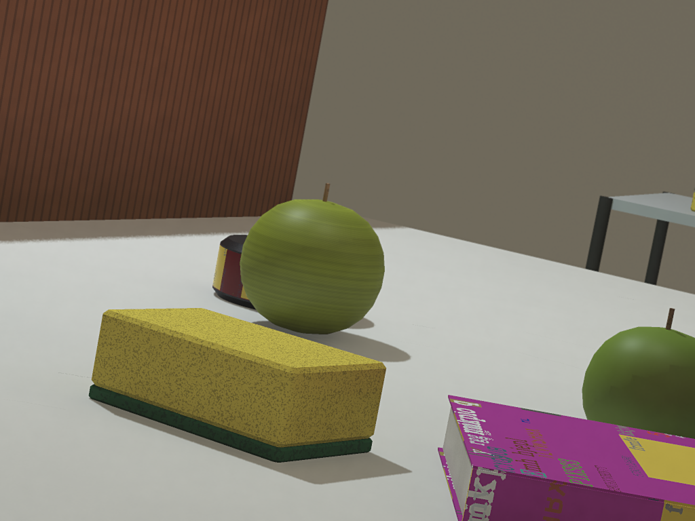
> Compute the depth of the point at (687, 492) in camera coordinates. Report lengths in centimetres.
83.8
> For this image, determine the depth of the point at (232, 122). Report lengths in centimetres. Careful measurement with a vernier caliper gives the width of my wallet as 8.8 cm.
183.3
